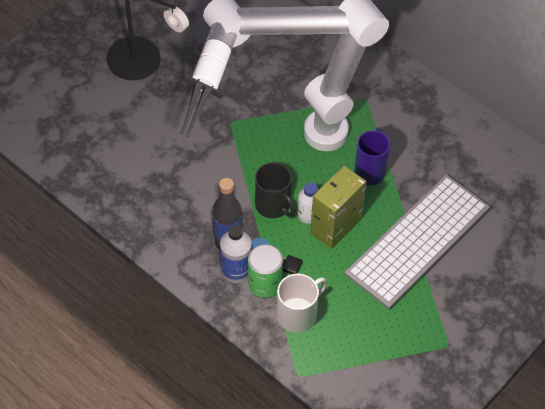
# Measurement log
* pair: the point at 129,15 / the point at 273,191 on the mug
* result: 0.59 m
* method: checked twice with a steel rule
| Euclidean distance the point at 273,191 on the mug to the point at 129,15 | 0.59 m |
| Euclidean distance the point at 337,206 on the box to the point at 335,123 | 0.32 m |
